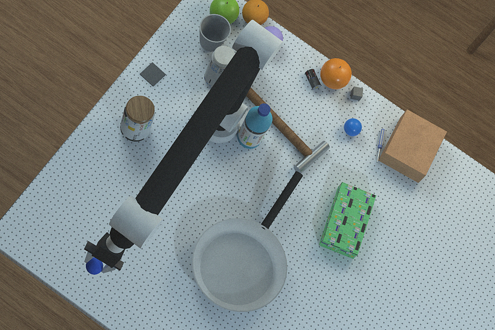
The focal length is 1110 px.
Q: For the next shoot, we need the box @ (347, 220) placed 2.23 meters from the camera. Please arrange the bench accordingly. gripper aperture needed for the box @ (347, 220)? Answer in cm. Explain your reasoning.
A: Depth ≈ 283.7 cm
Endpoints: (329, 214), (366, 226)
Size in the image = √((366 - 329)² + (226 - 214)²) = 39 px
Actual size = depth × size in the image / focal length = 283.7 × 39 / 1110 = 10.0 cm
